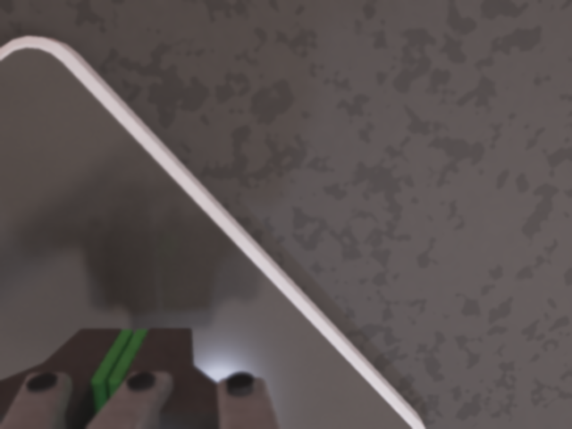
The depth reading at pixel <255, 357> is 0.127 m.
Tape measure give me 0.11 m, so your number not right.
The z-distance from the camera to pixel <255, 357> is 0.11 m.
